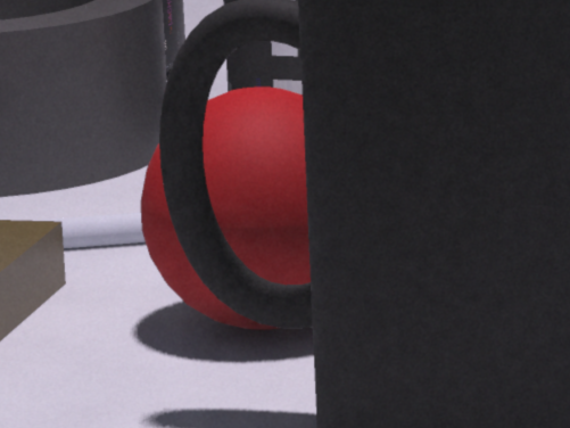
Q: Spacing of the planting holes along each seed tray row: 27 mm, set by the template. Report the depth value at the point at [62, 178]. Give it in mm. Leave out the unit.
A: 970
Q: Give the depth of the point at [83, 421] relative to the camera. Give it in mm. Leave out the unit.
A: 766
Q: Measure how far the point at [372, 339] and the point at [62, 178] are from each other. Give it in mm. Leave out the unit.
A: 276
